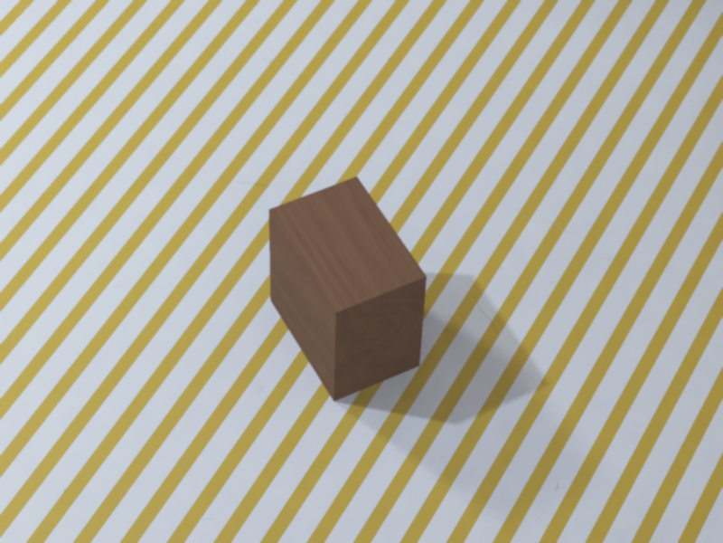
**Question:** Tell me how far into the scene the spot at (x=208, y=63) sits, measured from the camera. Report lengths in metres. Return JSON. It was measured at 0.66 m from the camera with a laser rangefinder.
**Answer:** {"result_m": 0.66}

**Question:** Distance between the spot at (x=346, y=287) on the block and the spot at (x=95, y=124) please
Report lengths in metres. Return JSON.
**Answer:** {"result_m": 0.136}

